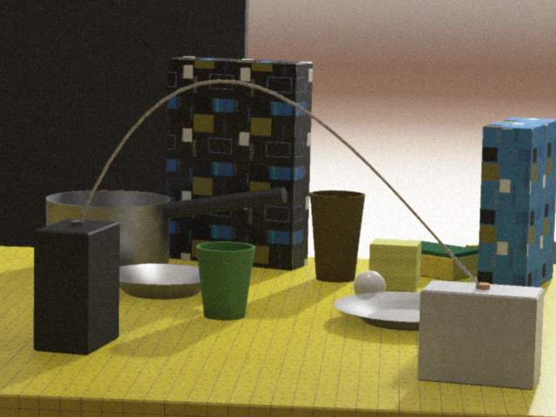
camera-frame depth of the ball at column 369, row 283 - 2.1 meters
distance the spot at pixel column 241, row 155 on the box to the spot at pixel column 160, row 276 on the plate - 0.2 meters
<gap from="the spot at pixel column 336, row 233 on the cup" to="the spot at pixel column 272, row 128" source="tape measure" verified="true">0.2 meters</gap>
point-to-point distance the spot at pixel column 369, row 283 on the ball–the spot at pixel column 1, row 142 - 2.3 meters
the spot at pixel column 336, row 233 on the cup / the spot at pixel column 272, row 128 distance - 0.2 meters
